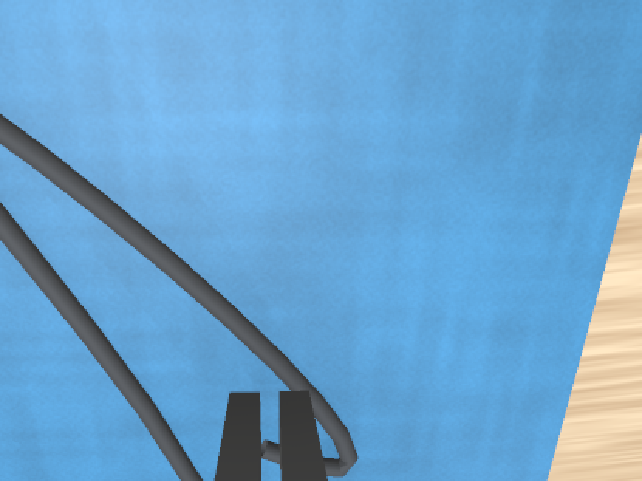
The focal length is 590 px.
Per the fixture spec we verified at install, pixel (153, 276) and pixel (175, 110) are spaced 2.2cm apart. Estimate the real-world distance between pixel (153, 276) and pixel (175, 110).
2.2cm
